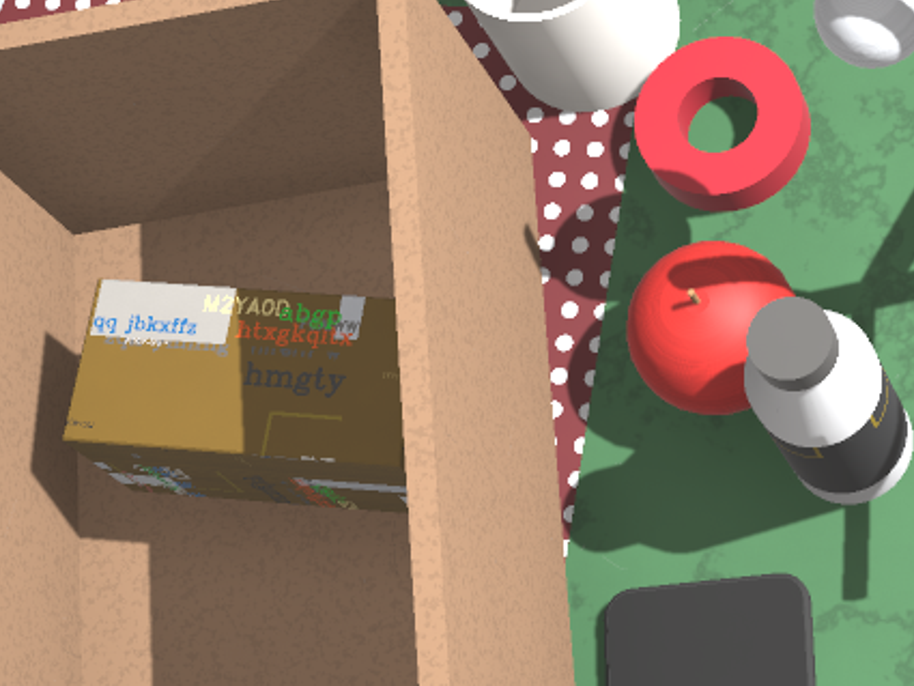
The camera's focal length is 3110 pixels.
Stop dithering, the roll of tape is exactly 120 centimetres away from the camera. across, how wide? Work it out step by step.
Depth = 120.0 cm (as stated)
Edges: (648, 161), (798, 86)
Size in pixels = sqrt((798 - 648)^2 + (161 - 86)^2) = 168 px
True size = depth * size in pixels / focal length = 120.0 * 168 / 3110 = 6.5 cm
